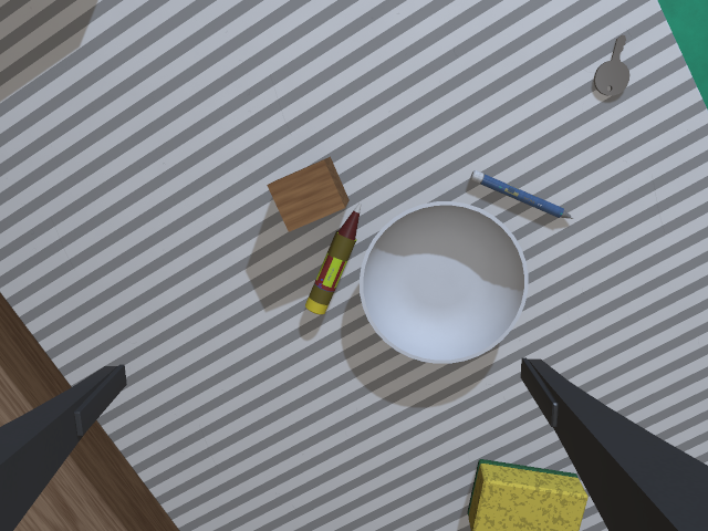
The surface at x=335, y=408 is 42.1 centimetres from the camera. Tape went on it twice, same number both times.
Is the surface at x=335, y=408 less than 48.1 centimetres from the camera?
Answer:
yep
